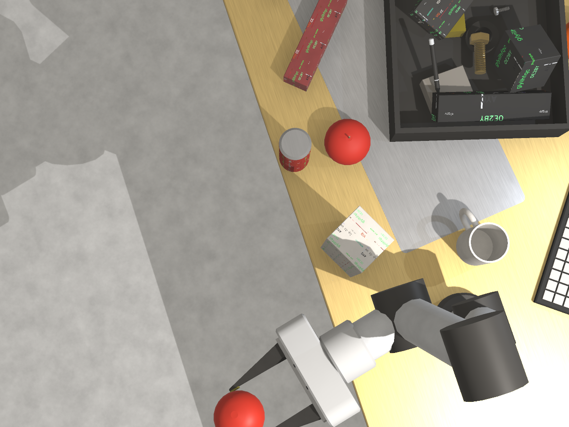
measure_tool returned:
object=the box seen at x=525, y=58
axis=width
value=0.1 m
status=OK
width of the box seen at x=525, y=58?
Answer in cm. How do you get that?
True size = 10.0 cm (your figure)
Answer: 10.0 cm
